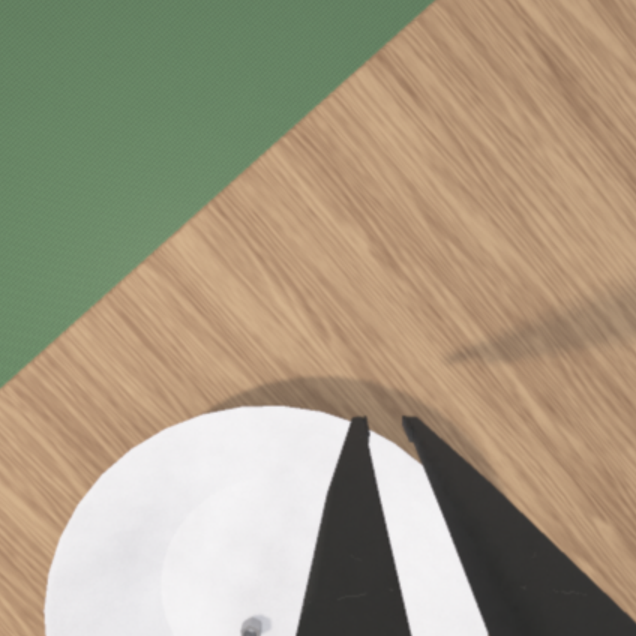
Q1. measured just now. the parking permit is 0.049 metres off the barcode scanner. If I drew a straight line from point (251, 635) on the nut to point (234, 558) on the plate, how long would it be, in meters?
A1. approx. 0.041 metres

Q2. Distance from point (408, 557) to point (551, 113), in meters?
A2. approx. 0.233 metres

